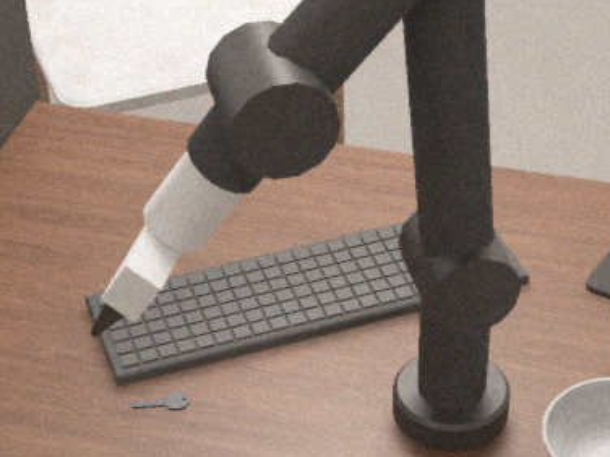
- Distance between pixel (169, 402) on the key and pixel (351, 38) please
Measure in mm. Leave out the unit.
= 492
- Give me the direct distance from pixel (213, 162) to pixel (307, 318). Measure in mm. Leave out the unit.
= 424
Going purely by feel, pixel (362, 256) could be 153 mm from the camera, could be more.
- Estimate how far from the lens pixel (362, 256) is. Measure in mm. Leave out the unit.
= 1637
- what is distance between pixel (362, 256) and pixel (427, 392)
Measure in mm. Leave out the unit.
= 244
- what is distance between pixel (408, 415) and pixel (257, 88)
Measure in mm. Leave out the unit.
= 435
